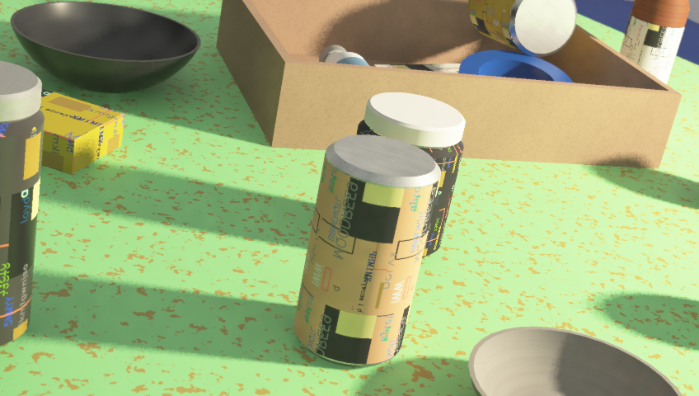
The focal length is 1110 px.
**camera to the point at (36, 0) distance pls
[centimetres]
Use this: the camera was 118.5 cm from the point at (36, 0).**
118.5

